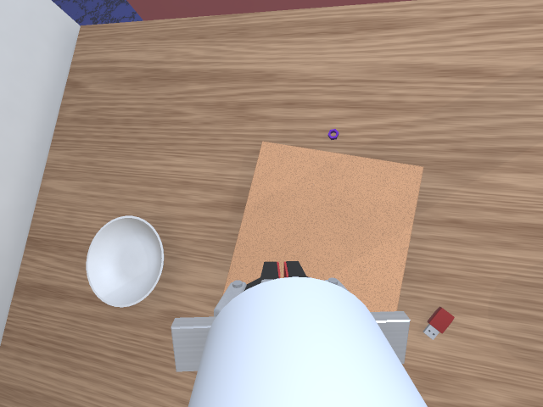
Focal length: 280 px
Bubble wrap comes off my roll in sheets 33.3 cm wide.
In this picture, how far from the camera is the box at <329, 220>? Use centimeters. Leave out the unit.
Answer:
34.2
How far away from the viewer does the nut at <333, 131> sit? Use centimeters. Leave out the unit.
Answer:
38.3
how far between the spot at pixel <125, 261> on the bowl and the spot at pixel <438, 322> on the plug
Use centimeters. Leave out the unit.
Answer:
42.9
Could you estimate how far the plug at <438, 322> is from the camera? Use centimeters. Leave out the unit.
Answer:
31.3
